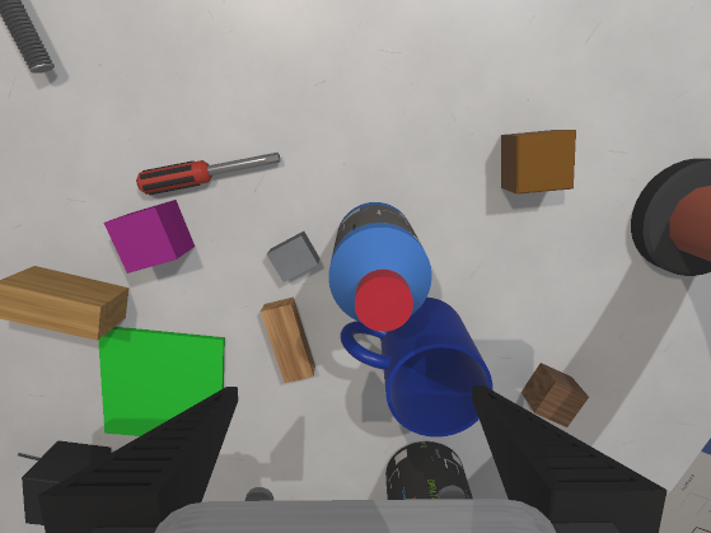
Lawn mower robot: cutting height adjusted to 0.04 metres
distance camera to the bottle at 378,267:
0.25 metres
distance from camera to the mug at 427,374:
0.4 metres
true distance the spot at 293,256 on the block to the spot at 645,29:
0.3 metres
